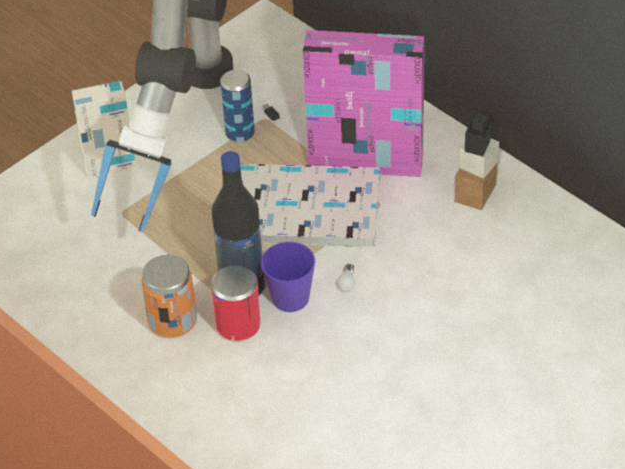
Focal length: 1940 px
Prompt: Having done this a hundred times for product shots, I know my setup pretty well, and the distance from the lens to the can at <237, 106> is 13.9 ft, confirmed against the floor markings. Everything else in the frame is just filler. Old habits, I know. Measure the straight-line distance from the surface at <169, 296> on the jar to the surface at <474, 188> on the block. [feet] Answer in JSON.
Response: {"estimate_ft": 2.4}

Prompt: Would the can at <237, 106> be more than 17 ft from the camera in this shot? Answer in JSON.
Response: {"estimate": false}

